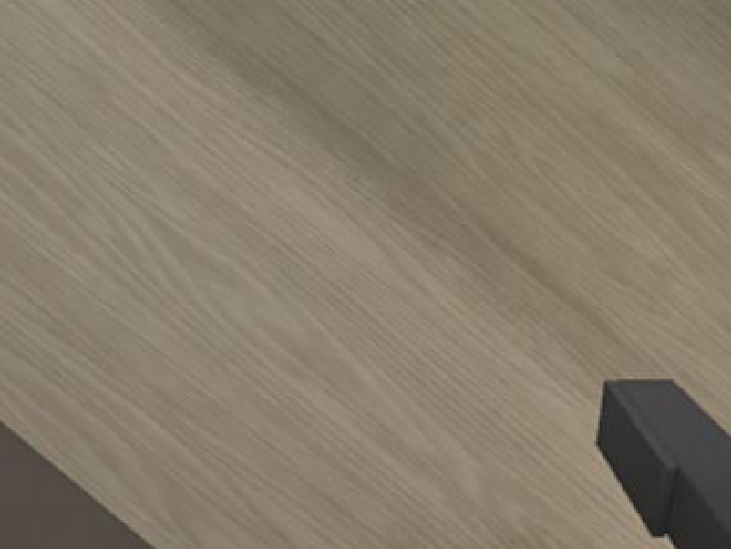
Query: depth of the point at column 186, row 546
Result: approximately 80.6 centimeters
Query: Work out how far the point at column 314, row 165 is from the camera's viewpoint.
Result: approximately 85.6 centimeters
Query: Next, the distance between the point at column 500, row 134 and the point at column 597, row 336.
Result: approximately 22.6 centimeters
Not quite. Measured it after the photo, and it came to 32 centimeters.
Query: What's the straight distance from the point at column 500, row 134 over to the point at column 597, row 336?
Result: 32 centimeters
